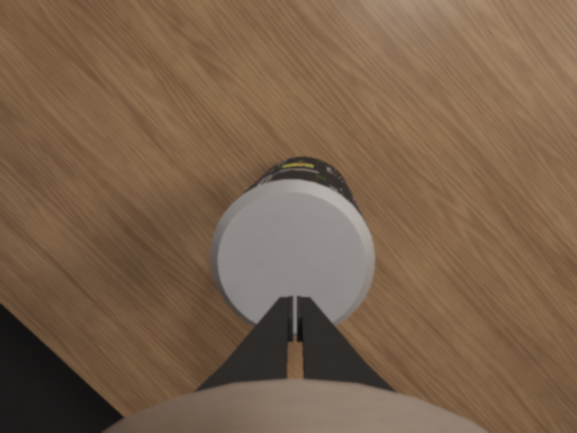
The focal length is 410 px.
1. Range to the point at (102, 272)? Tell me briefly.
Roughly 0.301 metres from the viewpoint.
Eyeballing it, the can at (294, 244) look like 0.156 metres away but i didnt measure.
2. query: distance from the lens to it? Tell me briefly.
0.159 metres, roughly.
